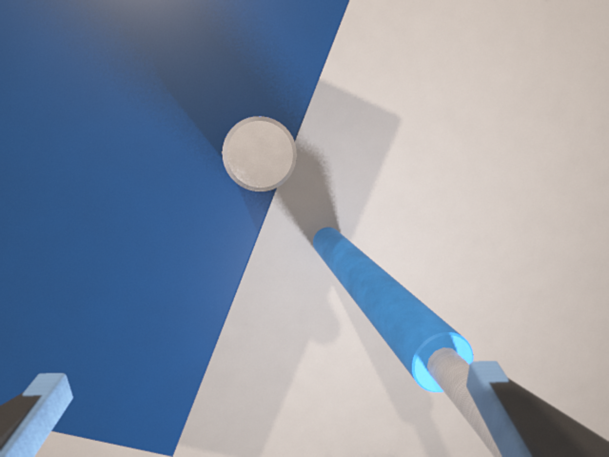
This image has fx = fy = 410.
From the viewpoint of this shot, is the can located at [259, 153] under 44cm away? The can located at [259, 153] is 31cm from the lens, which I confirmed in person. Yes.
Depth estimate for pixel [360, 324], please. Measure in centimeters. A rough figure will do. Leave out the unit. 112
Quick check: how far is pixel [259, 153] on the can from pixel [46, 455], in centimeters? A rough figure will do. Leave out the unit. 115
